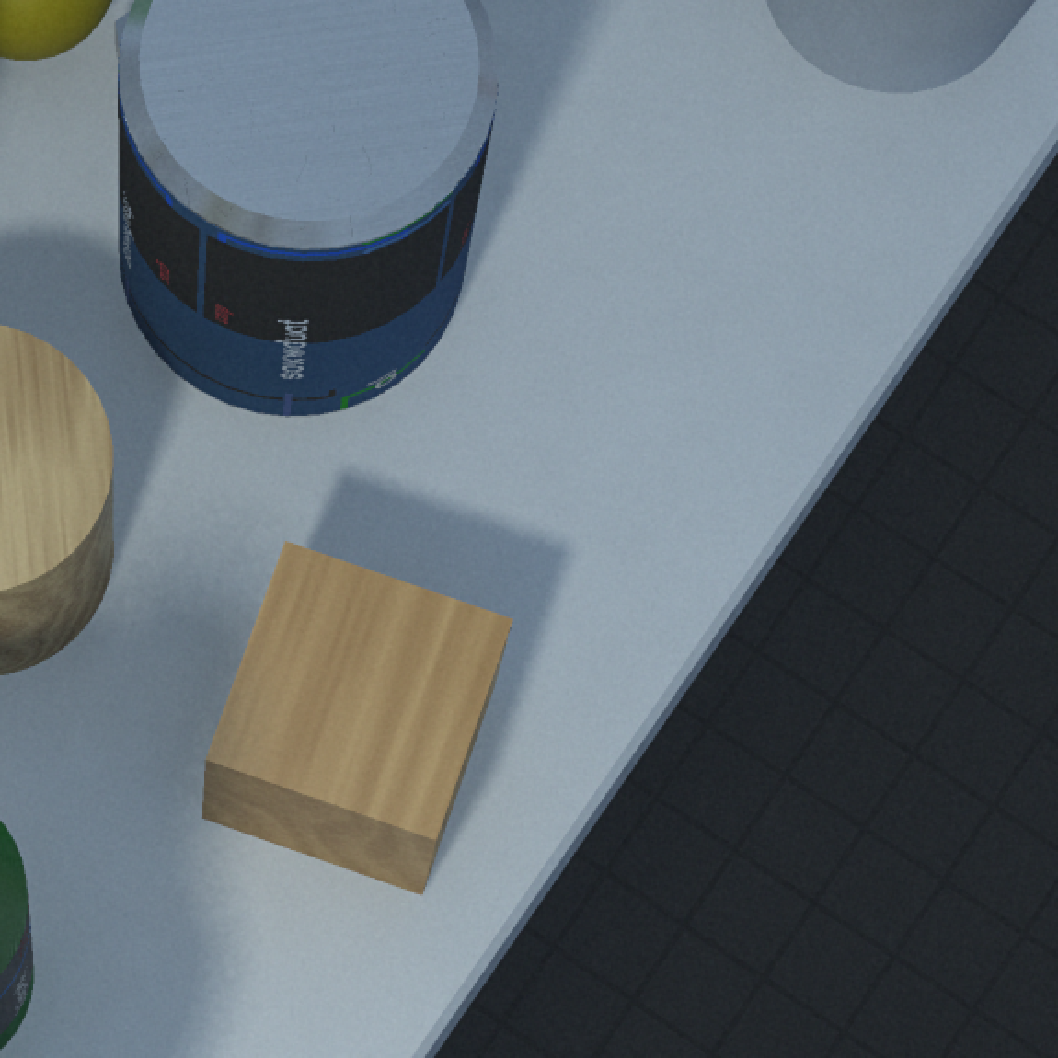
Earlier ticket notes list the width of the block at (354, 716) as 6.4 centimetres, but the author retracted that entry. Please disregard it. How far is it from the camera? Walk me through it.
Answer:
Real span: about 4.9 cm
Endpoints: (236, 677), (469, 757)
Span in pixels = sqrt((469 - 236)^2 + (757 - 677)^2) = 246 px
Focal length: about 4850 px
Depth = focal length * real span / span in pixels = 4850 * 4.9 / 246 = 96.6 cm
